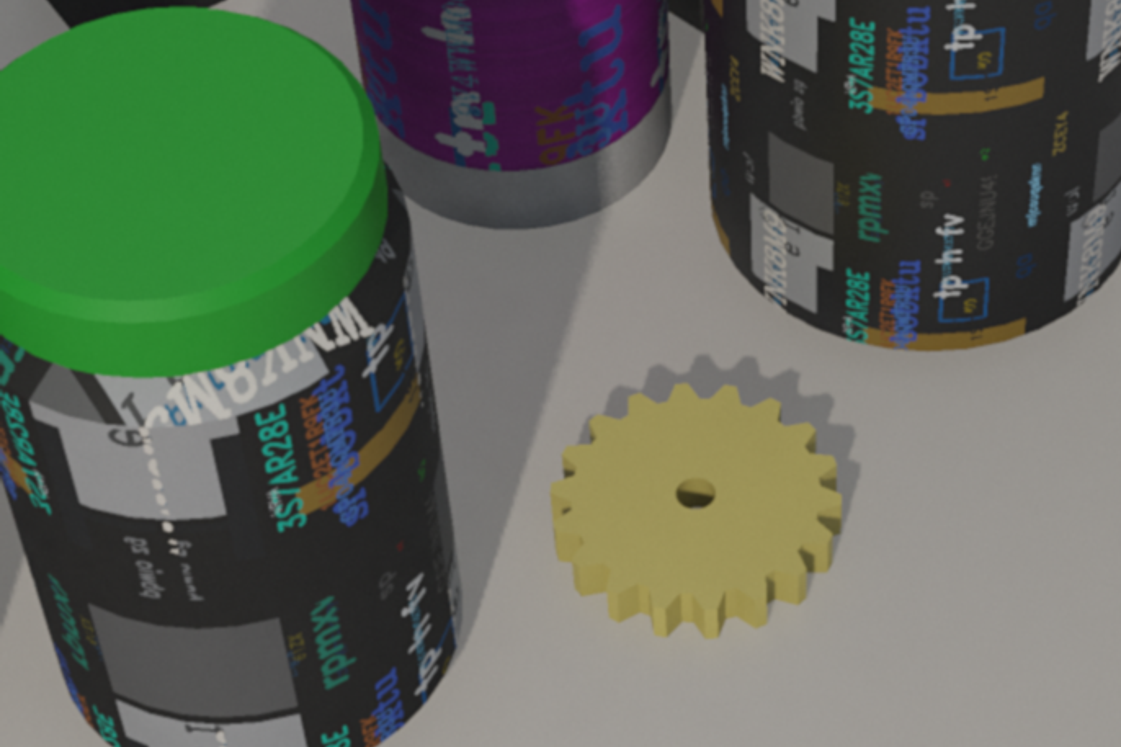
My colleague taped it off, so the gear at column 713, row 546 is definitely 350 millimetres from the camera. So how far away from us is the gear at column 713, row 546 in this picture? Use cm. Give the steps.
Distance from the camera = 35.0 cm (given)
No estimate is needed, so the answer is 35.0 cm.
